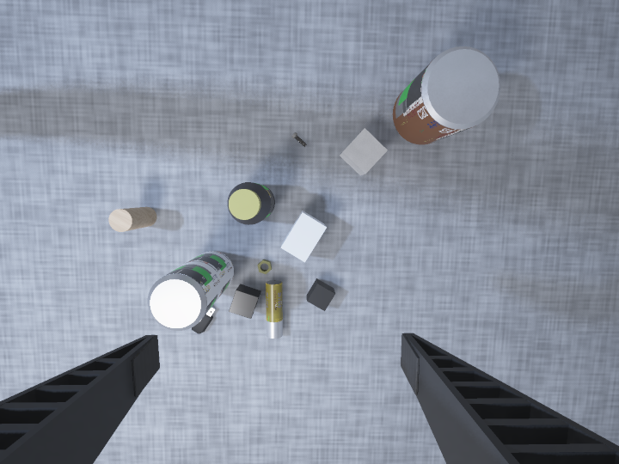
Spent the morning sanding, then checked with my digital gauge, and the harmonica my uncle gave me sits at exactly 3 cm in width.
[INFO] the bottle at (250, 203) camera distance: 33 cm.
